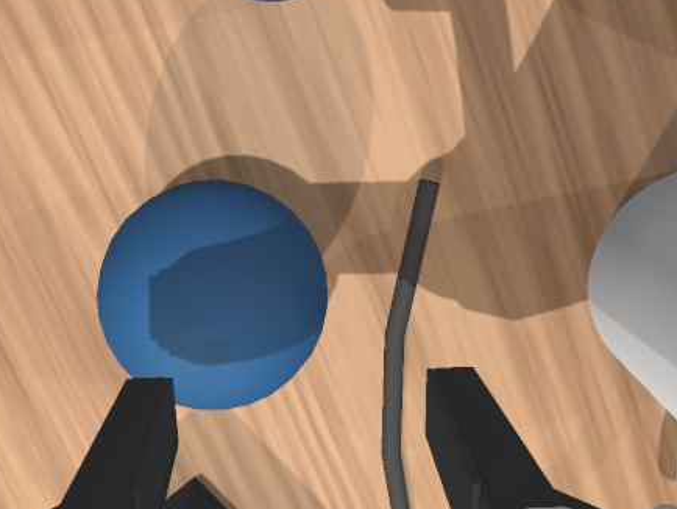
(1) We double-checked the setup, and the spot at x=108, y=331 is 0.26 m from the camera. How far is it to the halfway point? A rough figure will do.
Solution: That comes to 0.13 m.
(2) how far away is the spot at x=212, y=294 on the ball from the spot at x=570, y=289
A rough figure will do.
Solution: I get 0.17 m.
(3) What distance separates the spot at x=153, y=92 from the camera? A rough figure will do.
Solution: The depth is 0.31 m.
